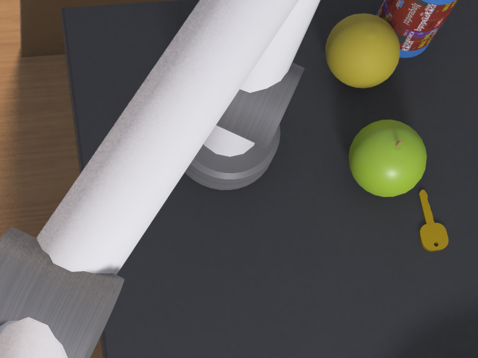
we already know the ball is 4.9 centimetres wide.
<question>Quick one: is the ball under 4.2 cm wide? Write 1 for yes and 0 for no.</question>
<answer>0</answer>
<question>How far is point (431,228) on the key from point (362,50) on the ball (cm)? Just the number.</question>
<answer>12.6</answer>
